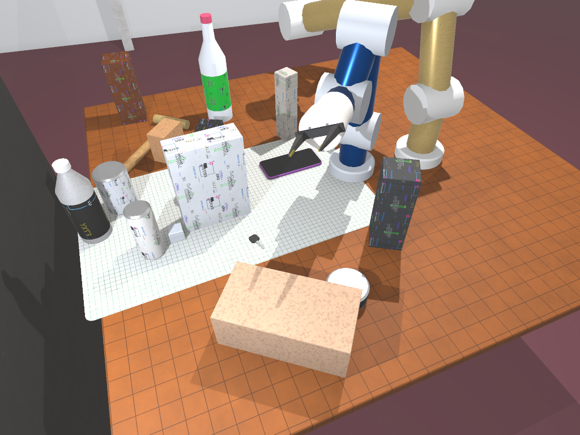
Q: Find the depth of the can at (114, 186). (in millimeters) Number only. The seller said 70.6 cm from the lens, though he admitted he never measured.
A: 891
